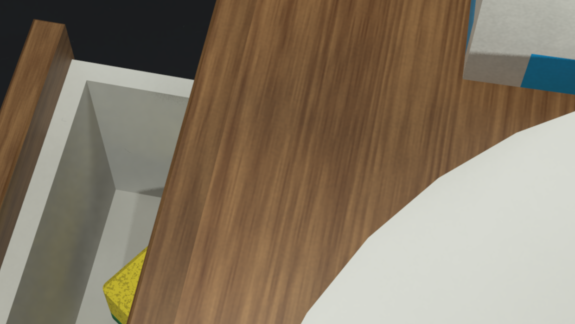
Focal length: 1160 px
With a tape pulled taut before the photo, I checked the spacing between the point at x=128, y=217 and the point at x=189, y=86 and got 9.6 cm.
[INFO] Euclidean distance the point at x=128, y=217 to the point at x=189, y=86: 9.6 cm
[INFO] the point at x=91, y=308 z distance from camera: 49.2 cm
